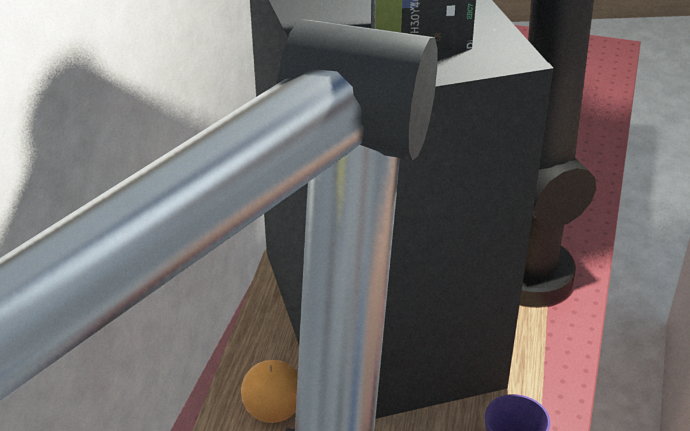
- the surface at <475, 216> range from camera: 113.6 cm.
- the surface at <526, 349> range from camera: 139.9 cm.
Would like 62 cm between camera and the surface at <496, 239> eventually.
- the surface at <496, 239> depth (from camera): 116.7 cm.
